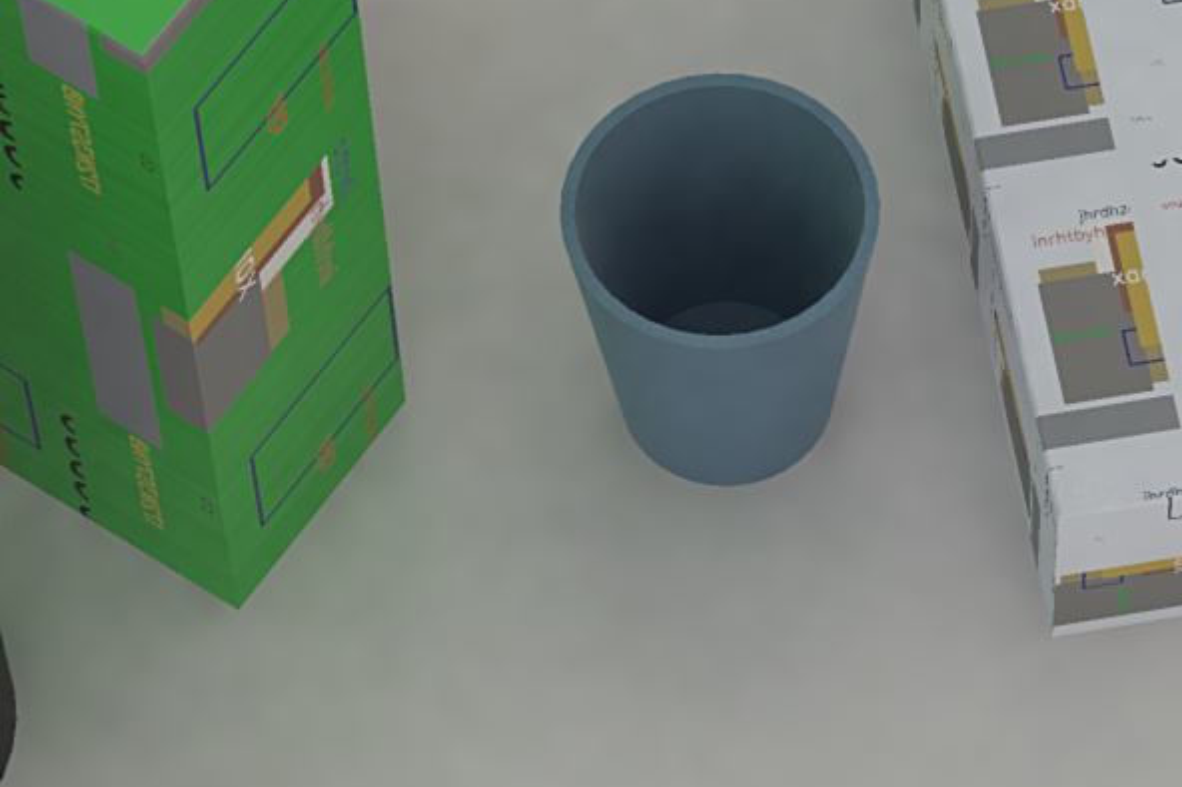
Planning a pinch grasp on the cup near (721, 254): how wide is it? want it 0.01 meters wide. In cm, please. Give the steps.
Distance from the camera ≈ 142.7 cm
Endpoints: (591, 323), (878, 224)
Apparent size = √((878 − 591)² + (323 − 224)²) = 304 px
Focal length ≈ 7000 px
Physical size = distance from the camera × apparent size ÷ focal length = 142.7 × 304 ÷ 7000 = 6.2 cm
